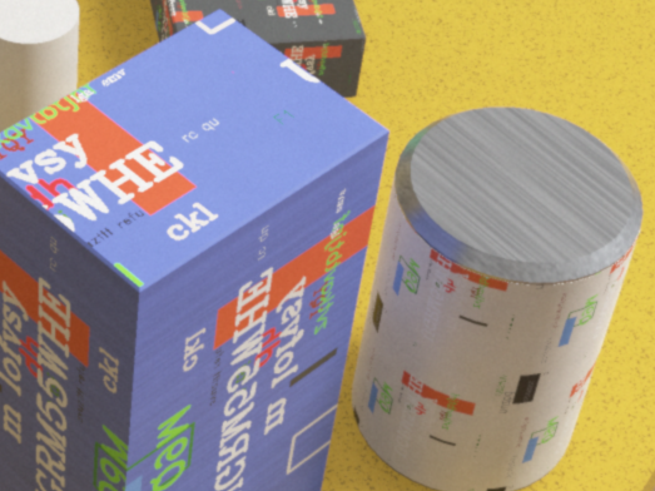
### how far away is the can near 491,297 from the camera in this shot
~57.4 cm

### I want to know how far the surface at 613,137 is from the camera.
~77.6 cm

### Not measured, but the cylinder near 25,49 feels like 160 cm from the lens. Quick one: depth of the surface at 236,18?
~75.1 cm

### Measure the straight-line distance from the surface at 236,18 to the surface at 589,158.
~19.8 cm

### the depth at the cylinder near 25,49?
~70.5 cm

